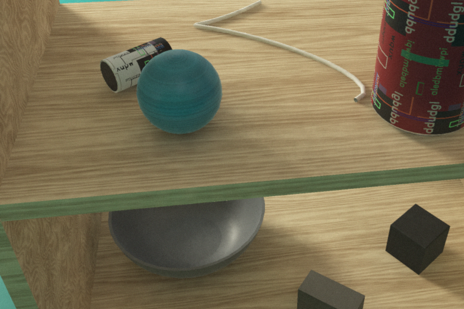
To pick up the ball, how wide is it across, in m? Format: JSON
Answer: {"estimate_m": 0.05}
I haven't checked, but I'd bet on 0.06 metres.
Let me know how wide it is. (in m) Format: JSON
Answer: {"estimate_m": 0.05}
